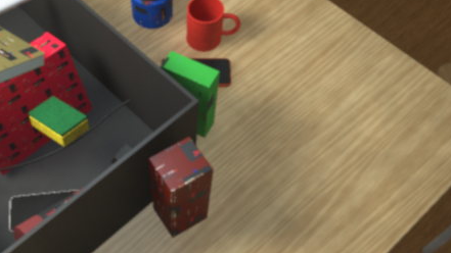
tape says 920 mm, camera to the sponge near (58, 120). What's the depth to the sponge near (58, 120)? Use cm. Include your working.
Depth ~ 92.0 cm (as stated)
So the depth is 92.0 cm.
